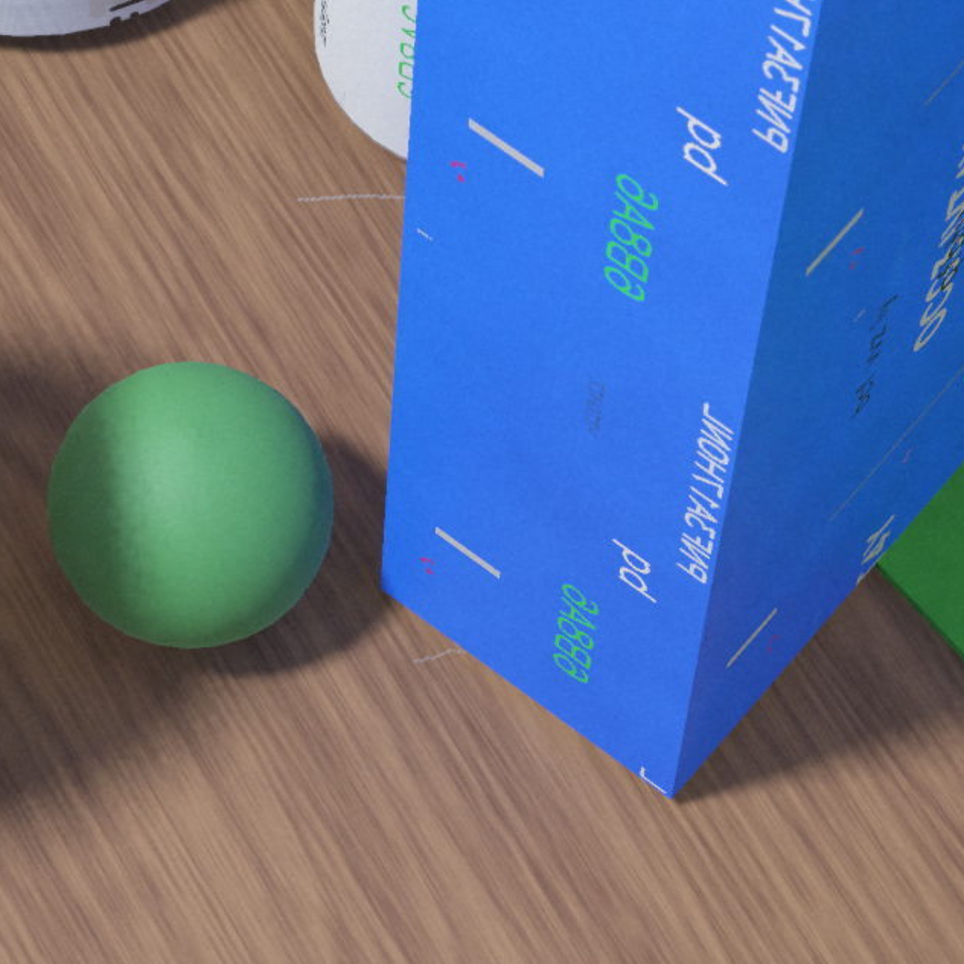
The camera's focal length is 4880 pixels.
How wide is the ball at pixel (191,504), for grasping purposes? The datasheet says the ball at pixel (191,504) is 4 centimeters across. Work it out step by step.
Actual size ≈ 4.0 cm (as stated)
So the width is 4.0 cm.
